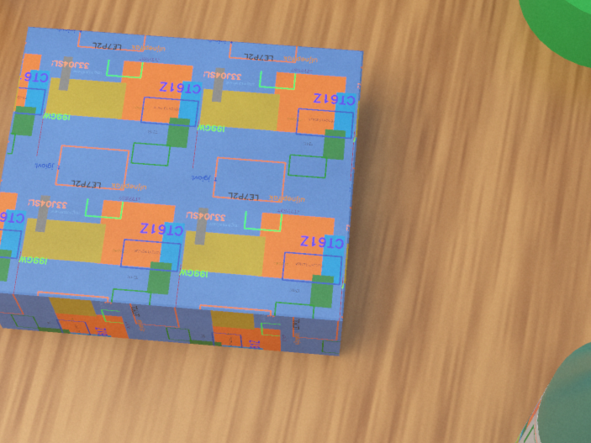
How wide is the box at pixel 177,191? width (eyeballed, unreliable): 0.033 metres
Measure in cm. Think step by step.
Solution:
Depth ≈ 67.8 cm
Edge pixels: (1, 175), (351, 203)
Apparent size = √((351 - 1)² + (203 - 175)²) = 351 px
Focal length ≈ 1430 px
True size = depth × apparent size / focal length = 67.8 × 351 / 1430 = 16.6 cm
